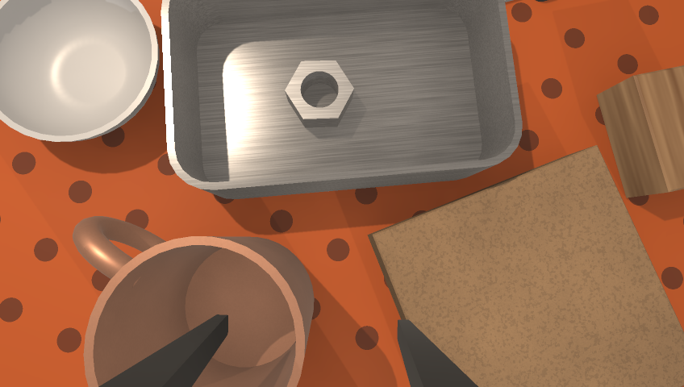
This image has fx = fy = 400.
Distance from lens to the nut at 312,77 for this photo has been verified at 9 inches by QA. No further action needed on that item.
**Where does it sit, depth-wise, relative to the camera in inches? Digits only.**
9

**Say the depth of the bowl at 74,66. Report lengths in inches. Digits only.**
9

